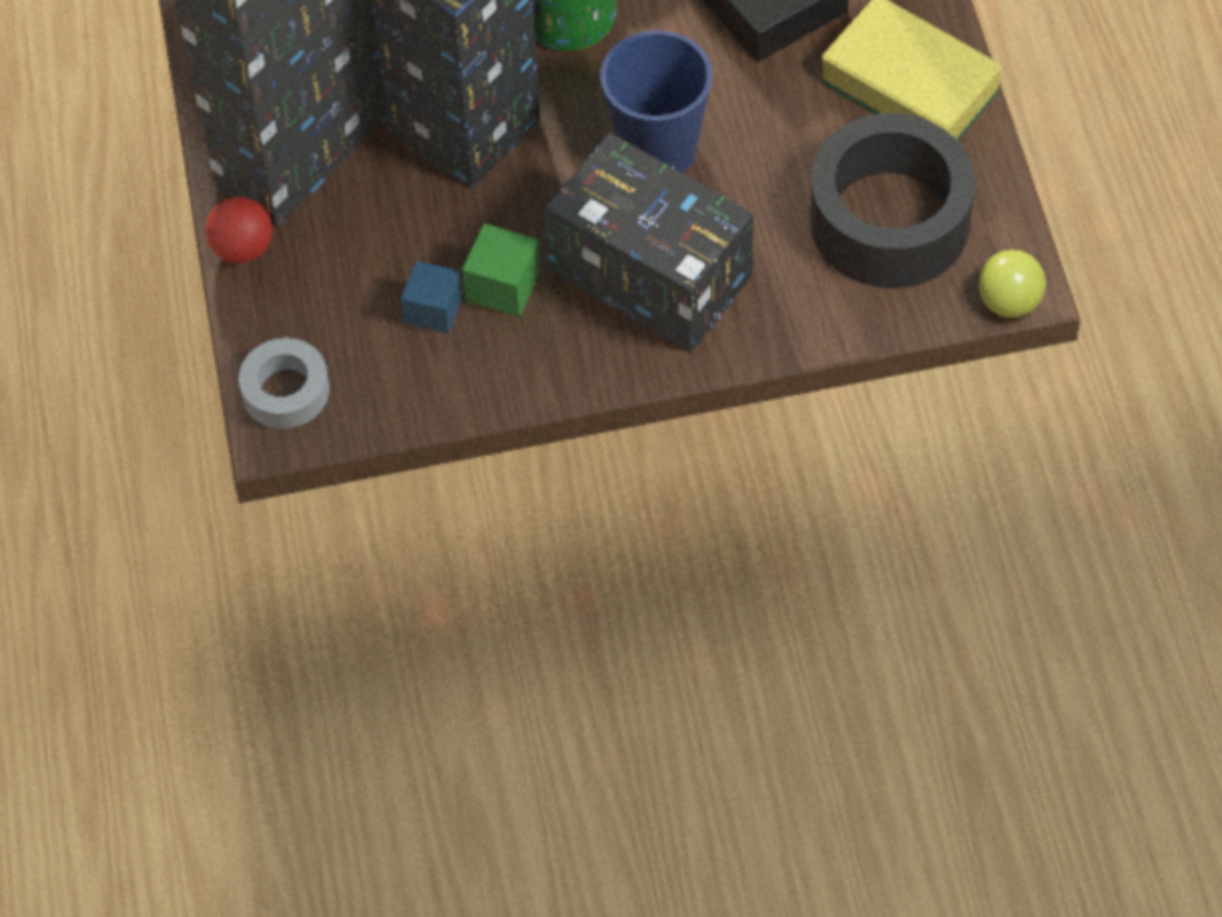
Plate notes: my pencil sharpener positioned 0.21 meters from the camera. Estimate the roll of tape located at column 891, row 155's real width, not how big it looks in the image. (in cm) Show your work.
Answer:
Distance from the camera ~ 214.3 cm
Edge pixels: (810, 197), (973, 204)
Size in pixels = sqrt((973 - 810)**2 + (204 - 197)**2) = 163 px
Focal length ~ 3320 px
Physical size = distance from the camera * size in pixels / focal length = 214.3 * 163 / 3320 = 10.5 cm
